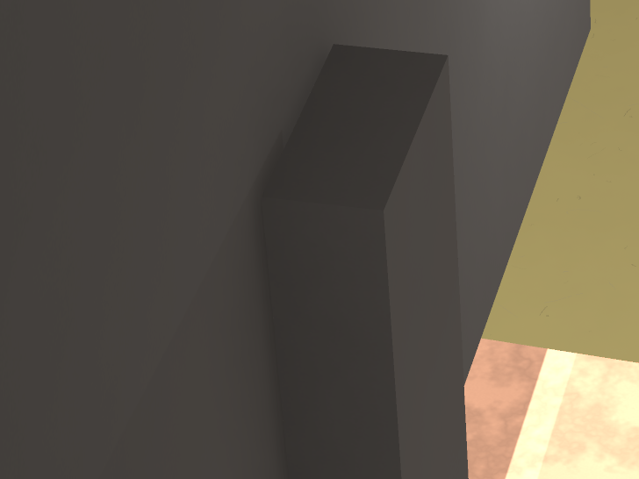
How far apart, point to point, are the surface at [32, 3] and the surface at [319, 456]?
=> 0.194 m
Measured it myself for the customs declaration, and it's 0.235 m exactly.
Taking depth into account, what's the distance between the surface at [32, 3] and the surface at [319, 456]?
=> 0.235 m
